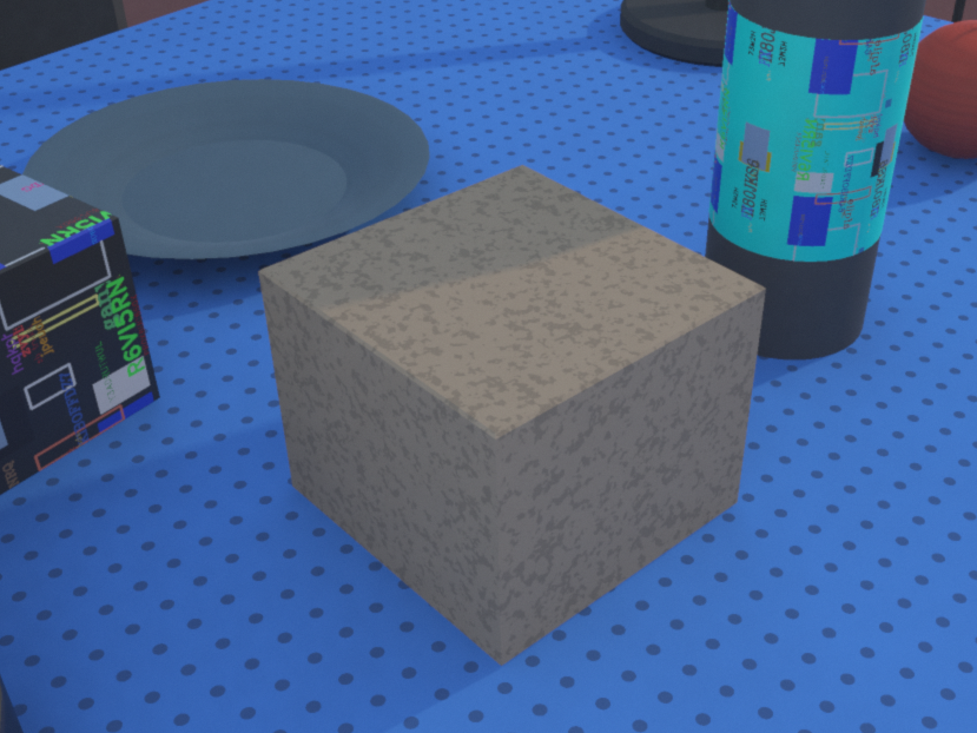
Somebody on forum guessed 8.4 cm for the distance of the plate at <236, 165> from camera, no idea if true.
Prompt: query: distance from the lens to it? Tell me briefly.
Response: About 53.6 cm.

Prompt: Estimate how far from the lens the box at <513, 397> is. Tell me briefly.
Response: 28.6 cm.

